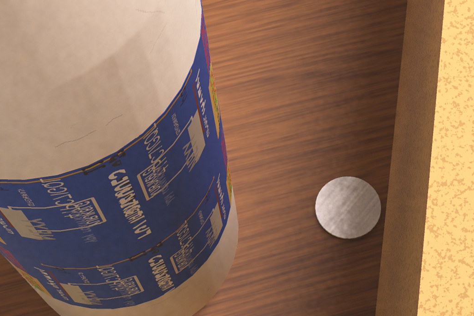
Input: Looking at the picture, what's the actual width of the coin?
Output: Approximately 2.4 centimetres.
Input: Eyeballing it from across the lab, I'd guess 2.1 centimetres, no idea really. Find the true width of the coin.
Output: Approximately 2.4 centimetres.
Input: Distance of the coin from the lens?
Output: Approximately 37.1 centimetres.
